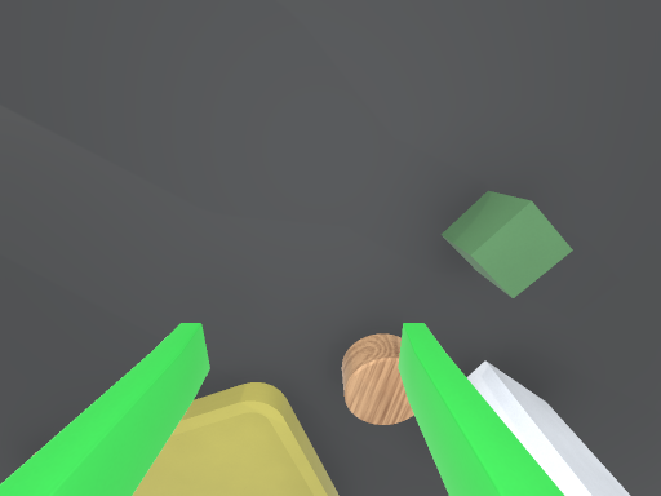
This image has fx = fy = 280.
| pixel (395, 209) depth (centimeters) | 12.9 |
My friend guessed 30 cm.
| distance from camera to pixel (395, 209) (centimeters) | 12.9 |
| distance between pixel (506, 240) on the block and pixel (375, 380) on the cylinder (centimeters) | 8.5 |
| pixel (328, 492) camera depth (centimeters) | 17.5 |
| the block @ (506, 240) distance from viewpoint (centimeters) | 10.6 |
